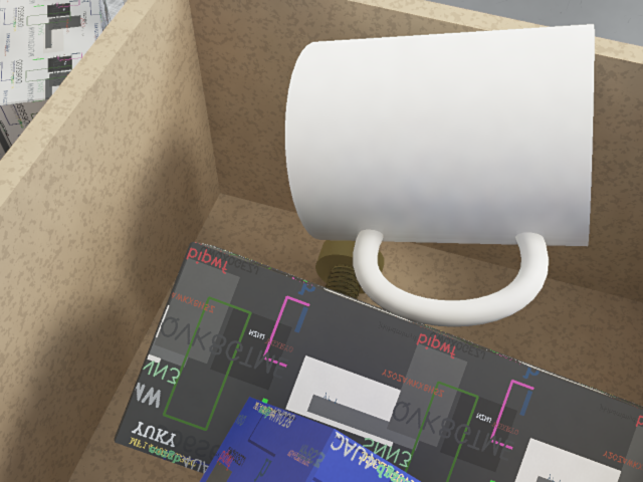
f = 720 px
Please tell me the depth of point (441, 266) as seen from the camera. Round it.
44 cm
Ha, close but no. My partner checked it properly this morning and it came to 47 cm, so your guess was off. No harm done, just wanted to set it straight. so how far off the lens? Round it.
47 cm
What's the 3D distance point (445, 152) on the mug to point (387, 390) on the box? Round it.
9 cm
